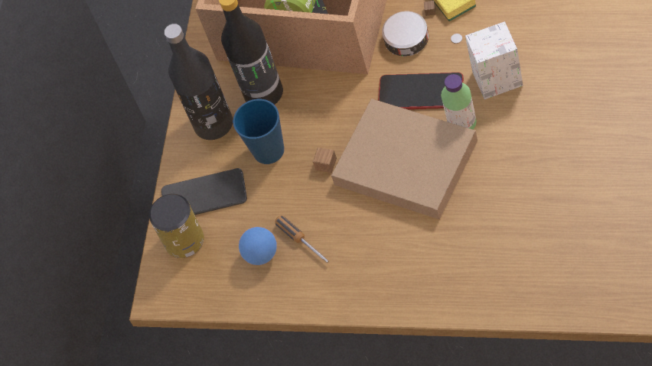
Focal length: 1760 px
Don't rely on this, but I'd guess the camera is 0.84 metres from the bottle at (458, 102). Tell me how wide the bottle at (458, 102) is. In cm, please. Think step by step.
Depth ≈ 311.6 cm
Edges: (443, 105), (471, 100)
Size in the image = √((471 - 443)² + (105 - 100)²) = 28 px
Physical size = depth · size in the image / focal length = 311.6 · 28 / 1760 = 5.0 cm
